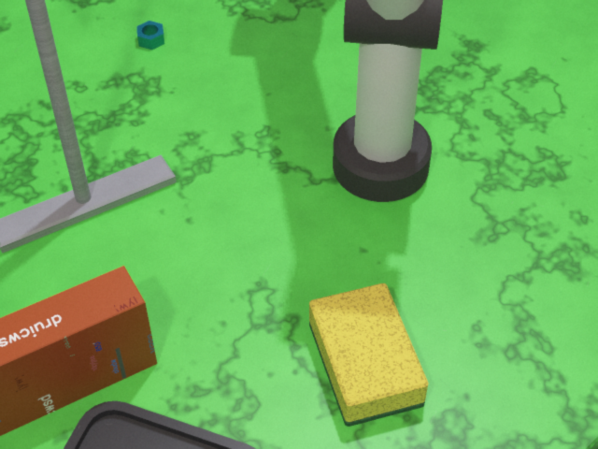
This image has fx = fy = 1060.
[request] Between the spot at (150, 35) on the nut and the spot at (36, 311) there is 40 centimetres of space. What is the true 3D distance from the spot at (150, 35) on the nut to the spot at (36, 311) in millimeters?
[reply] You said it's 400 millimetres.
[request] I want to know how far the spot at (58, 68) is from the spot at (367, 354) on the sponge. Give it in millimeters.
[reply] It comes to 311 millimetres.
